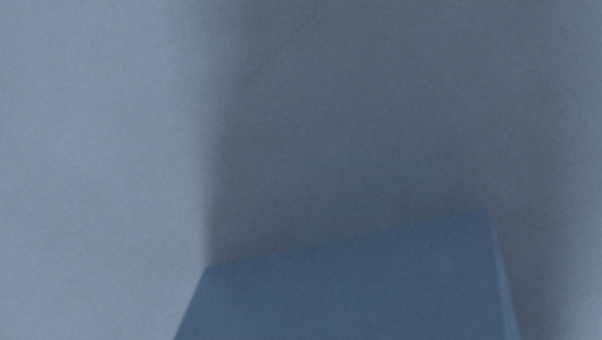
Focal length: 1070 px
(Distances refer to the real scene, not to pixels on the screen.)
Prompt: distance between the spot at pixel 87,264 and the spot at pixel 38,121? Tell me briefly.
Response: About 1in, straight-line.

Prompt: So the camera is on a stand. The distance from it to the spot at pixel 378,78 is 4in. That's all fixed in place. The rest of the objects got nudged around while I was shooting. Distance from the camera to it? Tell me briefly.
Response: Based on your figure, 4in.

